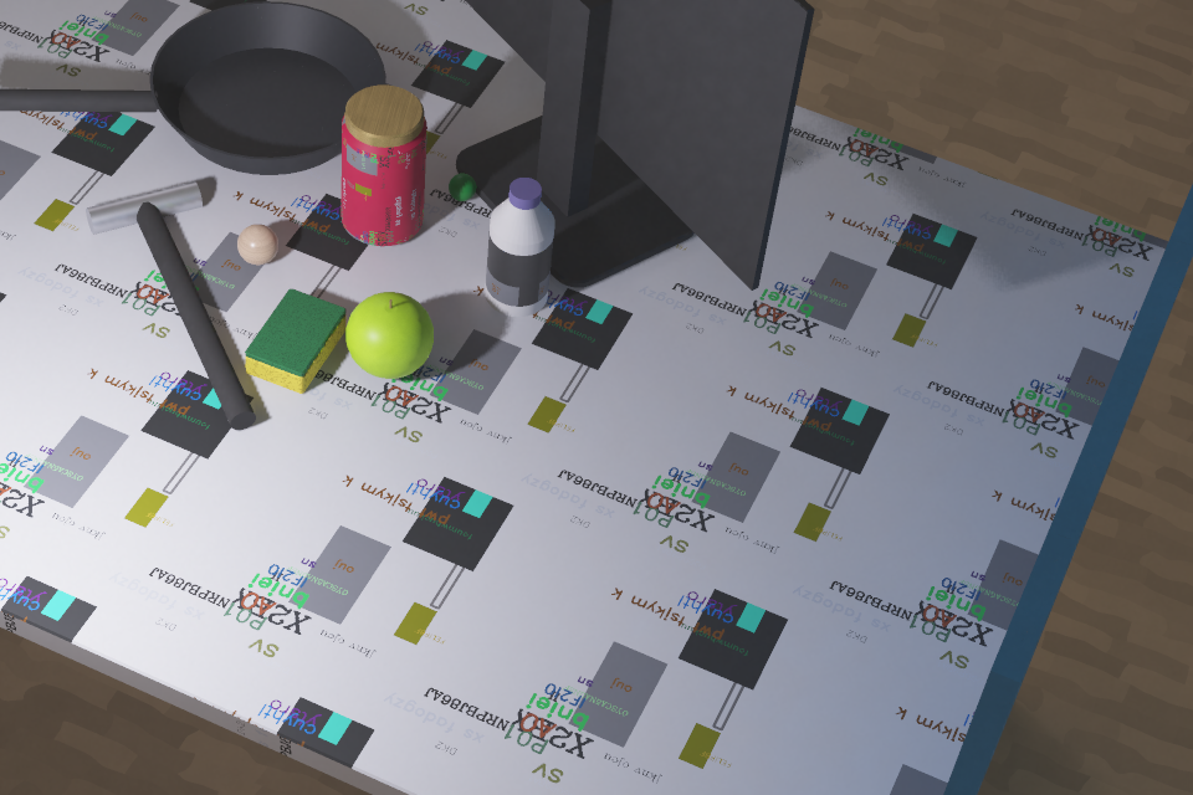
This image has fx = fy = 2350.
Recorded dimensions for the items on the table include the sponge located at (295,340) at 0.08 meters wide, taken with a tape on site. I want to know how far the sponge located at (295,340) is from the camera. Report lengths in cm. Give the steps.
Actual size ≈ 8.0 cm, as given
Endpoints: (265, 320), (324, 359)
Apparent size = √((324 − 265)² + (359 − 320)²) = 71 px
Depth = focal length × actual size ÷ apparent size = 2350 × 8.0 ÷ 71 = 264.8 cm
